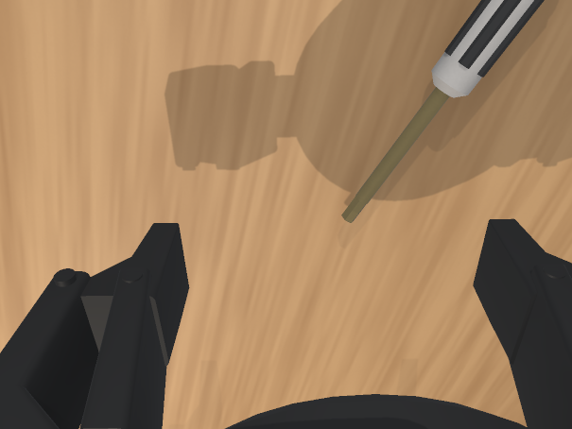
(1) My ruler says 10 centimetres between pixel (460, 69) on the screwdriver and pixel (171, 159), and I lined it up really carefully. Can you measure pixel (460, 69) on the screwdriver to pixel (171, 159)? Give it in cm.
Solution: 10 centimetres
